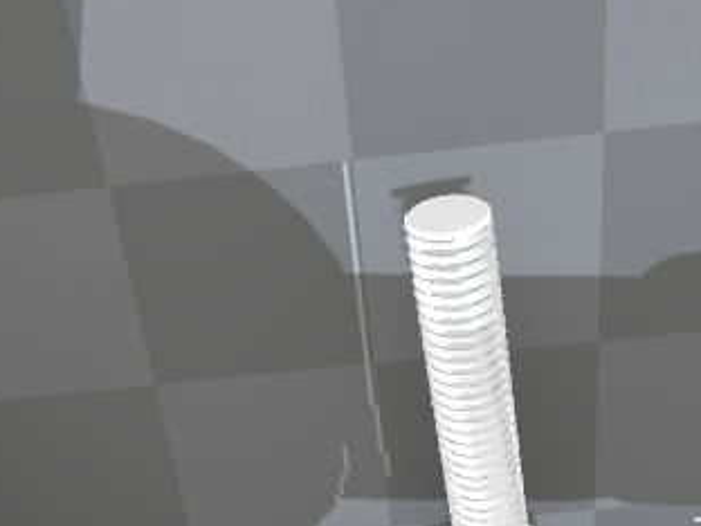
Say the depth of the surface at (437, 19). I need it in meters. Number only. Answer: 0.101
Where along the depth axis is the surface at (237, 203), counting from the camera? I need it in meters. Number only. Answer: 0.111
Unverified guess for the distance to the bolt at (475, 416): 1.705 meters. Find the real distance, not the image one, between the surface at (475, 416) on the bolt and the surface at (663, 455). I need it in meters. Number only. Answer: 0.035
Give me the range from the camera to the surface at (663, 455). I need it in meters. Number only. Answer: 0.132
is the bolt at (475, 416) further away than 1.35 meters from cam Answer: no
